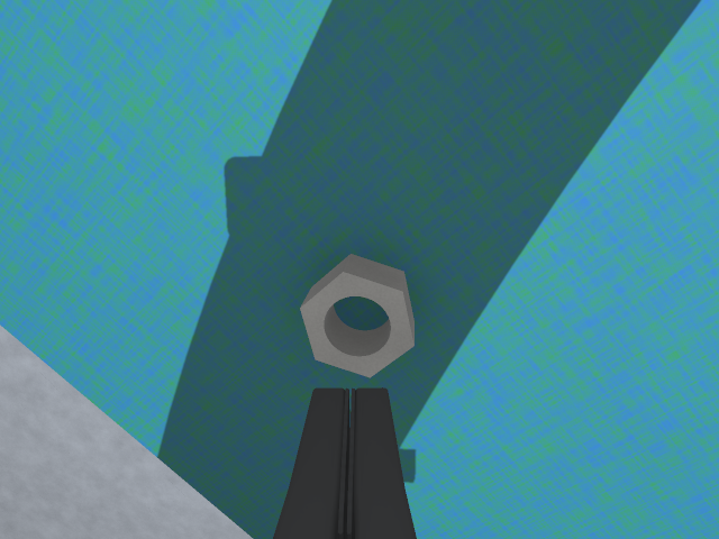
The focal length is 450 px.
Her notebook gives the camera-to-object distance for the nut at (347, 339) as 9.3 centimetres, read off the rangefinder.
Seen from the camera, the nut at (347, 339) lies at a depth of 9.3 centimetres.
